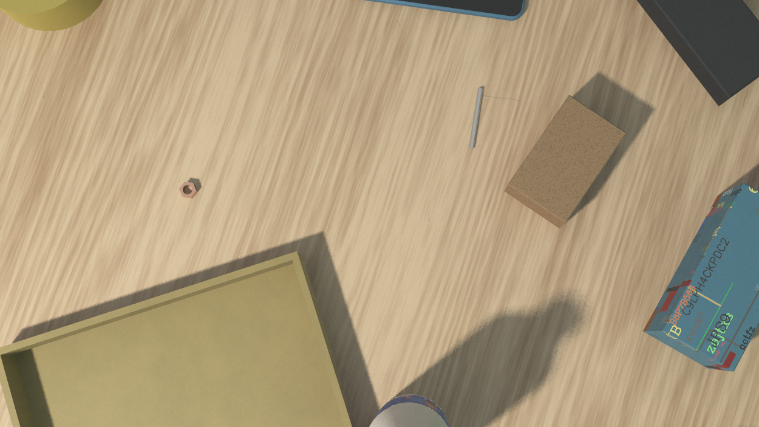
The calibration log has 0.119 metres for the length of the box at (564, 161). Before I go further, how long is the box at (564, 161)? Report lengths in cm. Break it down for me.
Actual span ≈ 11.9 cm (given)
There's nothing to calculate: the length is 11.9 cm.
